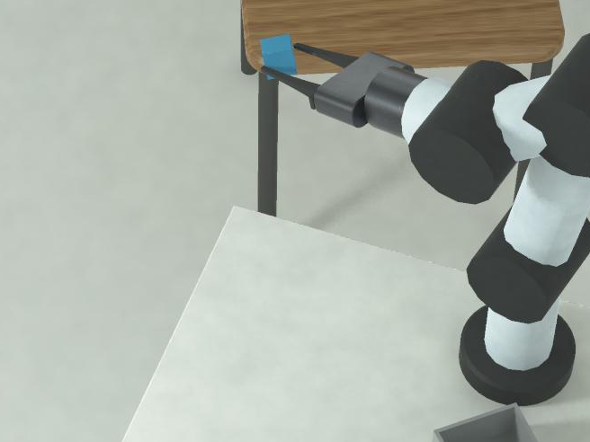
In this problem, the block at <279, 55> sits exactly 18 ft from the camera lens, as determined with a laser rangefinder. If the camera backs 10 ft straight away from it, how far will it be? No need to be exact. 28 ft
